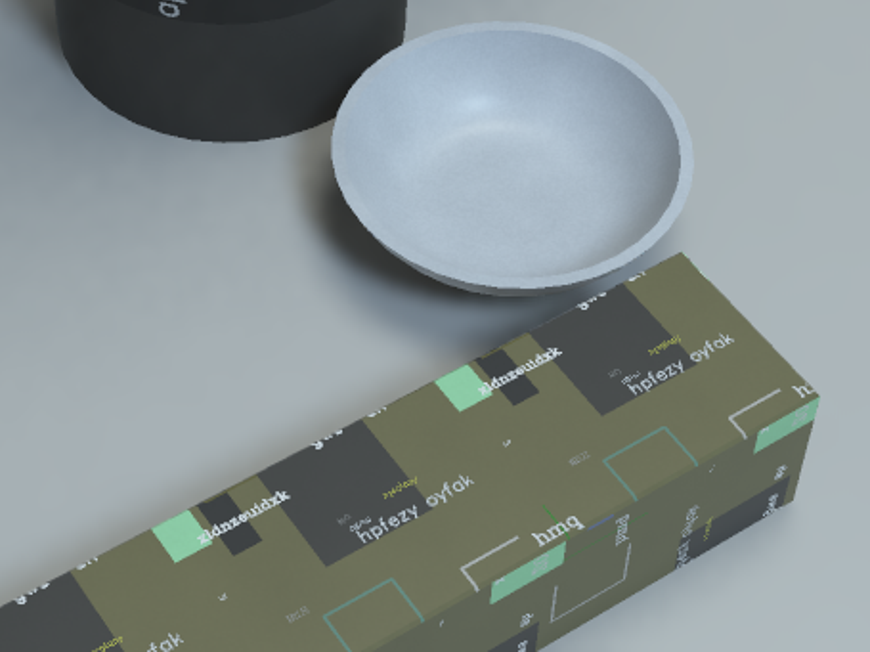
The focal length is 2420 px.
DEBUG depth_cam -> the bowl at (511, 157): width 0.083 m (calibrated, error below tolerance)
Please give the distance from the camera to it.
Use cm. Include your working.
Physical span ≈ 8.3 cm (your figure)
Endpoints: (333, 158), (693, 158)
Span in the image = 693 - 333 = 360 px
Distance = focal length * physical span / span in the image = 2420 * 8.3 / 360 = 55.8 cm
